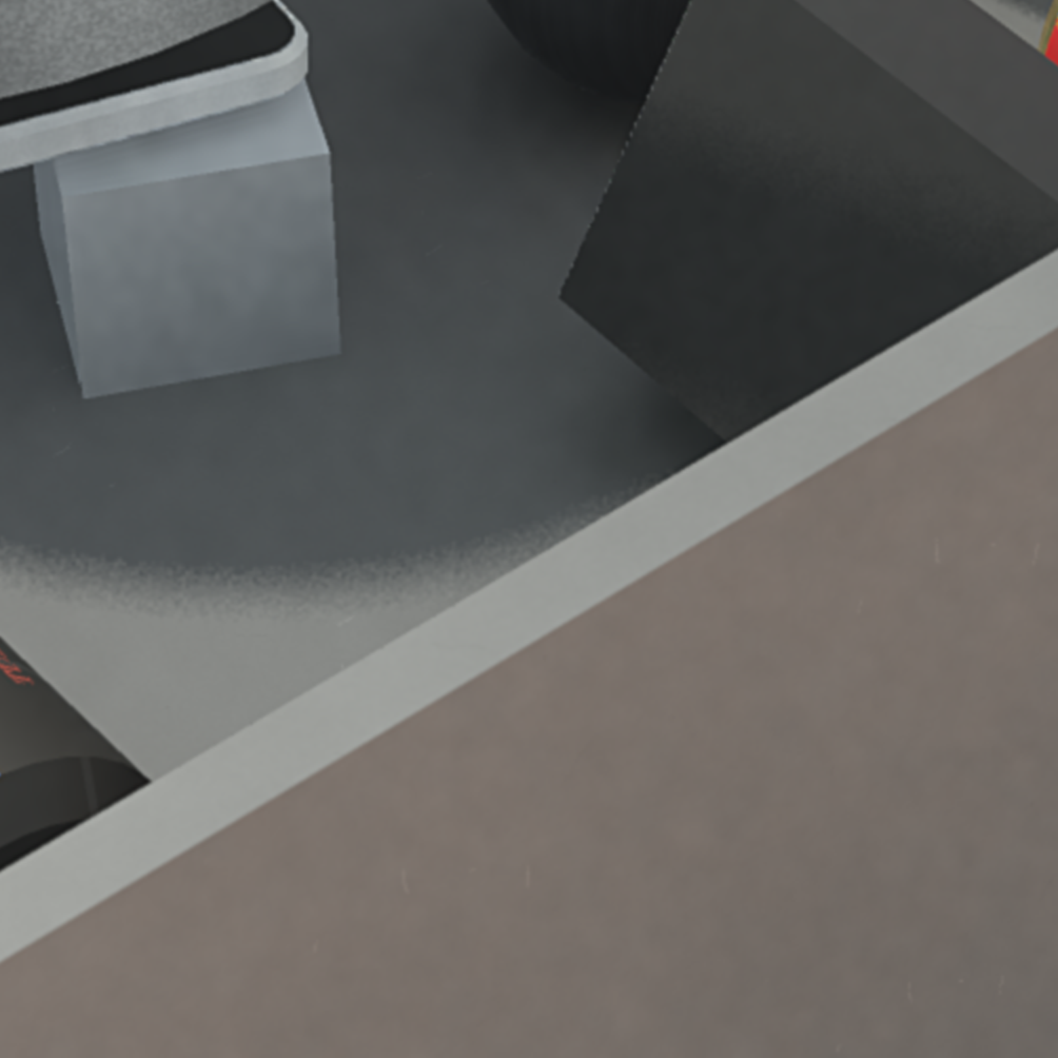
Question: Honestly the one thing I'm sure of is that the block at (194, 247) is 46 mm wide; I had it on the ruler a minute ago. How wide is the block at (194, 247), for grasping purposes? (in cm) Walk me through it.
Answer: Physical size: about 4.6 cm (from the question)
Answer: 4.6 cm
